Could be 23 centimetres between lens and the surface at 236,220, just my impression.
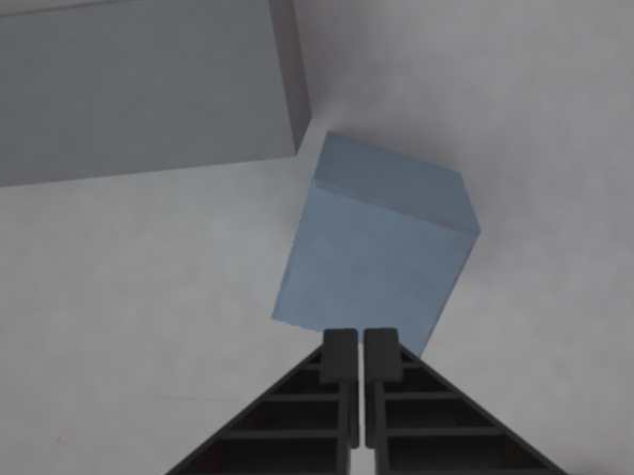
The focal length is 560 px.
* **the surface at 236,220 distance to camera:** 18.5 centimetres
